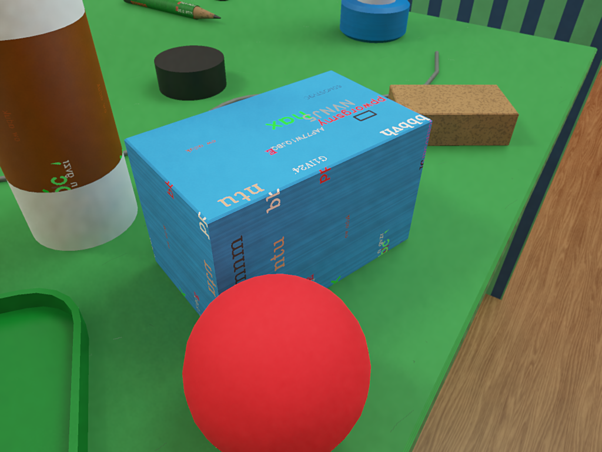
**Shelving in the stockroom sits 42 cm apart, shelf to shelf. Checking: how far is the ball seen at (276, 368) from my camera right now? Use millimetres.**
143mm.

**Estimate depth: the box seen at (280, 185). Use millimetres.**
186mm.

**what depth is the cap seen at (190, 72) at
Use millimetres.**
390mm.

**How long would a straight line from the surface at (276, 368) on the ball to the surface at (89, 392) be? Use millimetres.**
105mm.

